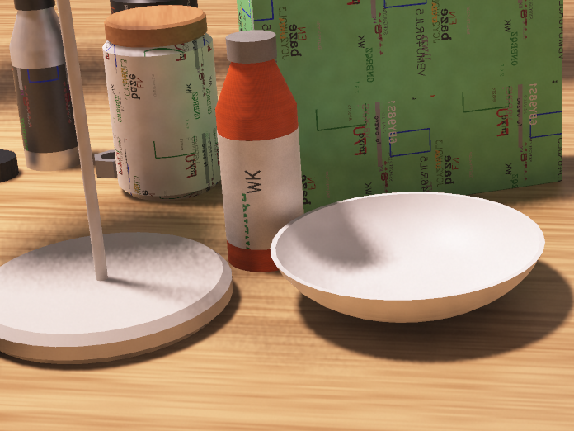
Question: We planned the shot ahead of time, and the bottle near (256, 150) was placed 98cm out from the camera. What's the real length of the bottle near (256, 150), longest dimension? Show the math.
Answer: Depth = 98.0 cm (as stated)
Opposite edges: (250, 31), (268, 270)
Size in pixels = √((268 − 250)² + (270 − 31)²) = 240 px
Focal length ≈ 1240 px
Real size = depth × size in pixels / focal length = 98.0 × 240 / 1240 = 19.0 cm
